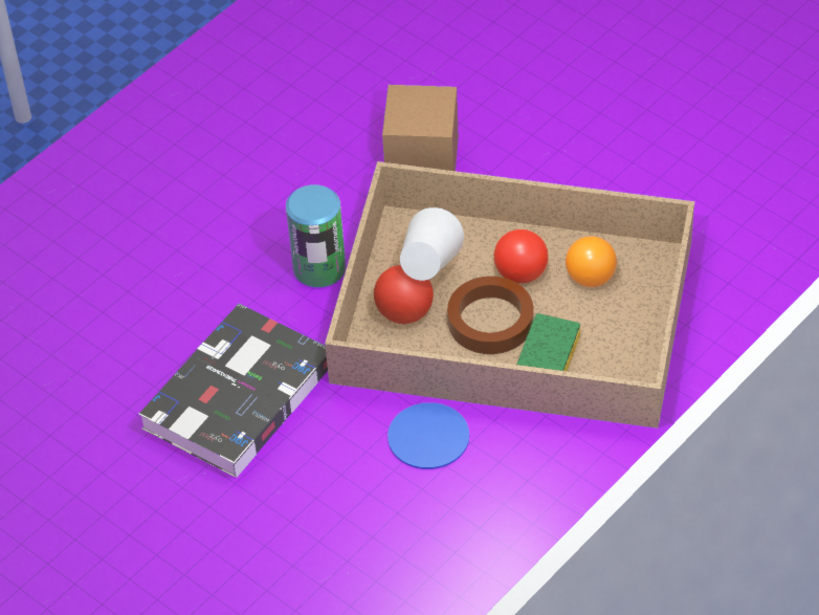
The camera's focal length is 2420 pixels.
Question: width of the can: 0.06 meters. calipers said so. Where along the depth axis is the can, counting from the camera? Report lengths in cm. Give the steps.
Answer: True size ≈ 6.0 cm (given)
Endpoints: (289, 239), (342, 233)
Size in pixels = √((342 - 289)² + (239 - 233)²) = 53 px
Distance = focal length · true size / size in pixels = 2420 · 6.0 / 53 = 274.0 cm
